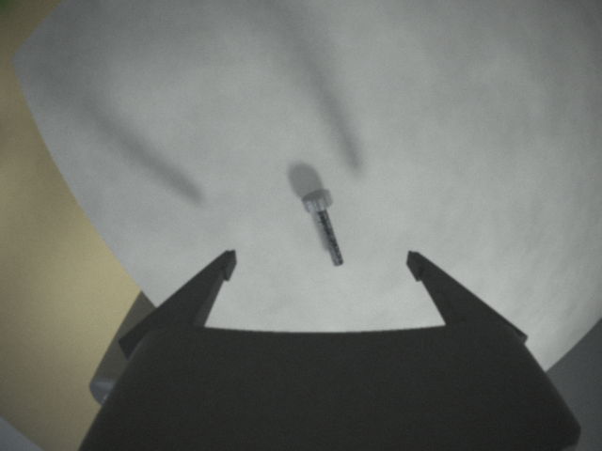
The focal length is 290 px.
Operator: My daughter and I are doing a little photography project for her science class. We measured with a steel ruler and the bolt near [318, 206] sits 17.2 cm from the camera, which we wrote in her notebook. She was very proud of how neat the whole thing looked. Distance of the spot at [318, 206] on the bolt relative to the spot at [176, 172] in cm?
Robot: 9.5
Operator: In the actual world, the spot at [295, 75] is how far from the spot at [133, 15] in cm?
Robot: 12
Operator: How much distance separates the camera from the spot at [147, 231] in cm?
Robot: 18.5
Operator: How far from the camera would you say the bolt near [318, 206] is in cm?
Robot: 17.2
